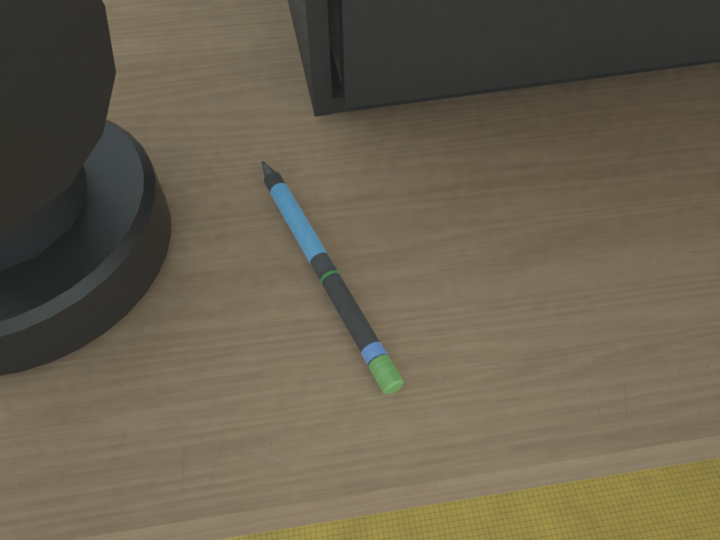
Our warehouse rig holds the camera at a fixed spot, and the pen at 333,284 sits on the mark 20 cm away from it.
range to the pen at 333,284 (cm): 20
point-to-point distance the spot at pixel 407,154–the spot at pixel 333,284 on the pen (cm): 8
